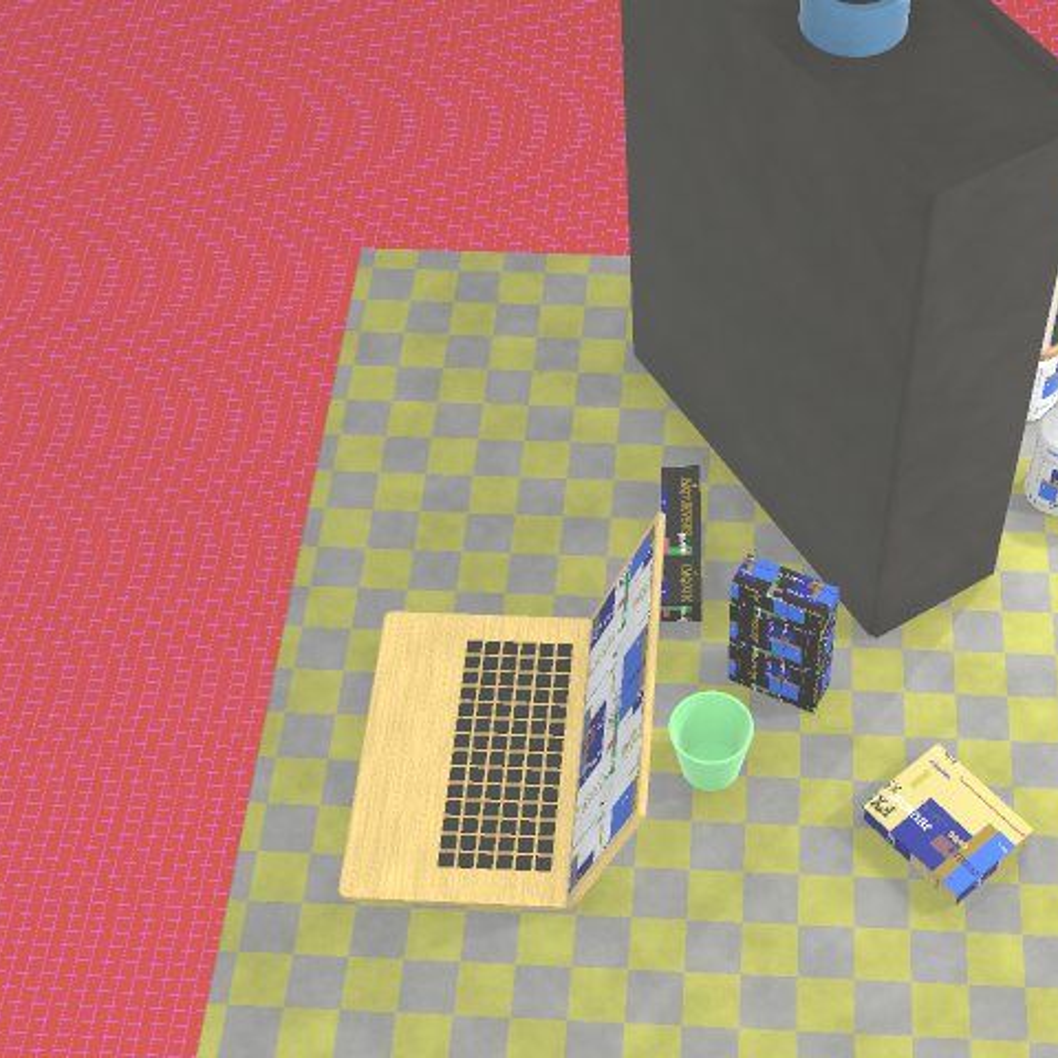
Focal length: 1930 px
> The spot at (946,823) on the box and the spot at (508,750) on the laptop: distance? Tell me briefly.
Roughly 0.44m.
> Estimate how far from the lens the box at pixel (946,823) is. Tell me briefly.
It's 1.89m away.
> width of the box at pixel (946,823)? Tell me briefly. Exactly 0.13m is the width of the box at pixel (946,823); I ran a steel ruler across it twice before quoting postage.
I'll go with the given 0.13m.
